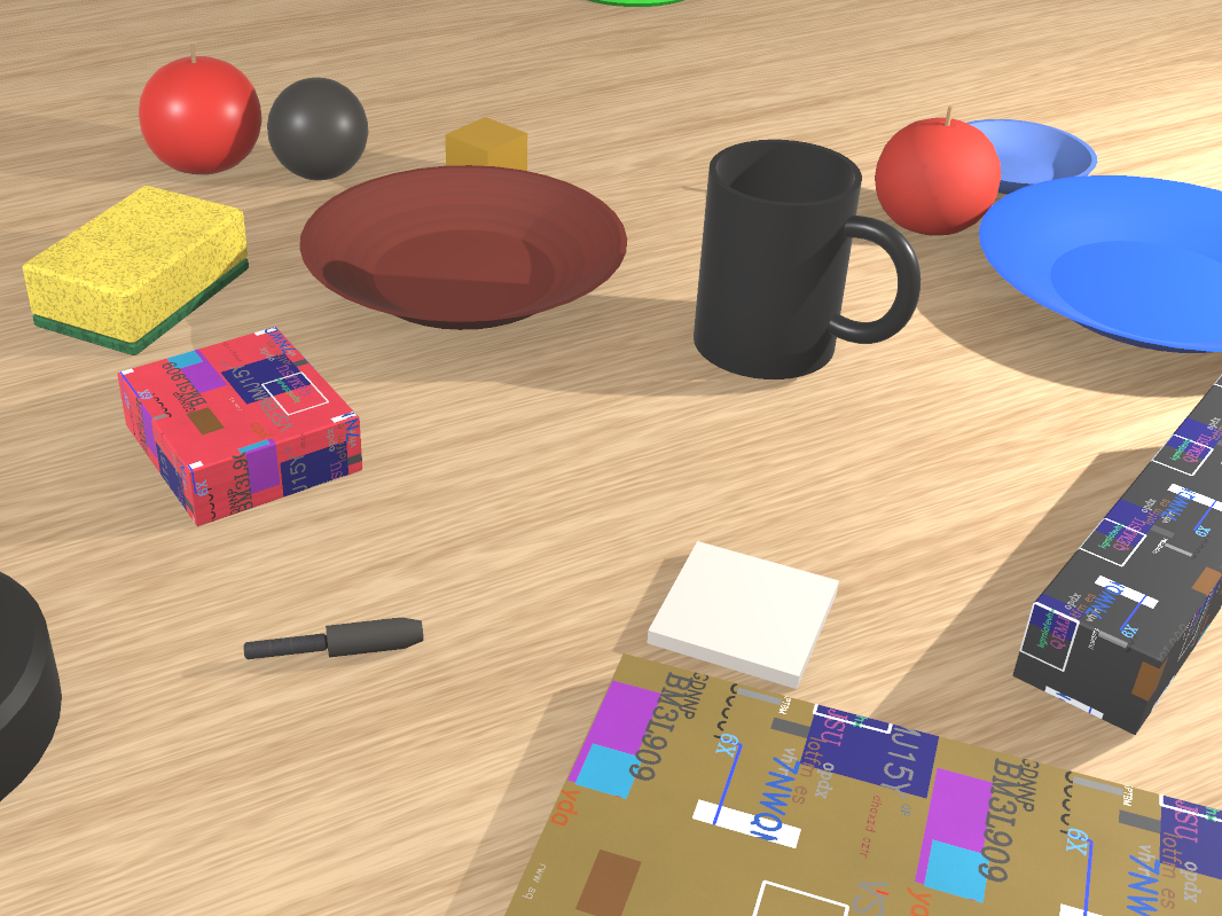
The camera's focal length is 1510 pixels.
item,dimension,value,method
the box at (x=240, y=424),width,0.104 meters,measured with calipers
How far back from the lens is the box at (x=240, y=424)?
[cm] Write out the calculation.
Actual span: about 10.4 cm (as stated)
Edges: (145, 453), (334, 390)
Apparent span = sqrt((334 - 145)^2 + (453 - 390)^2) = 199 px
Depth = focal length * actual span / apparent span = 1510 * 10.4 / 199 = 78.9 cm
